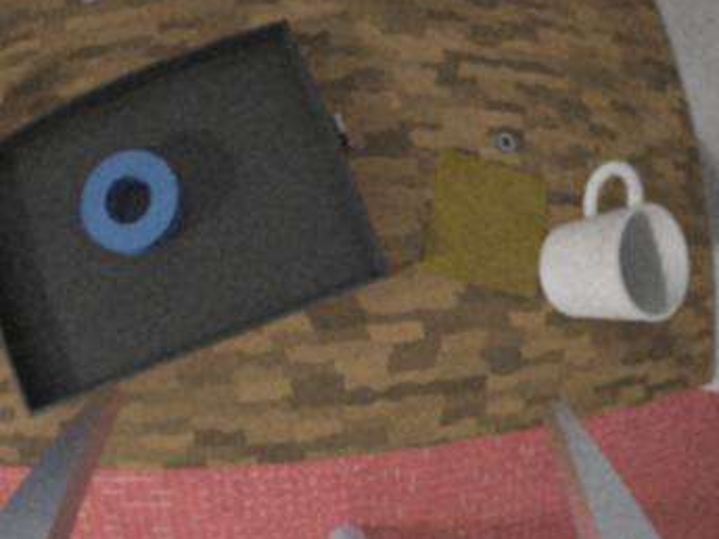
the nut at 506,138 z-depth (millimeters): 316
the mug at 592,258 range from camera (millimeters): 257
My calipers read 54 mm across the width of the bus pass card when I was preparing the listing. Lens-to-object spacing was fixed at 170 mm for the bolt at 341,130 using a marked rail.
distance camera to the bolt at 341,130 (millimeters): 170
